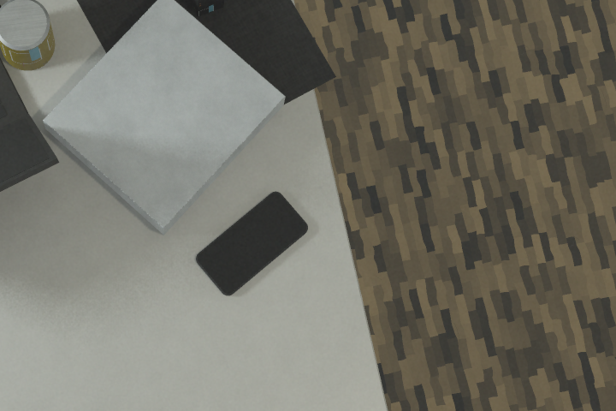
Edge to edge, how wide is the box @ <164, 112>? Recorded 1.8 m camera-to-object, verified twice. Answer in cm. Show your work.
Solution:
Depth = 180.0 cm, as given
Opposite edges: (101, 179), (225, 44)
Apparent size = √((225 − 101)² + (179 − 44)²) = 183 px
Focal length ≈ 1910 px
Physical size = depth × apparent size / focal length = 180.0 × 183 / 1910 = 17.2 cm
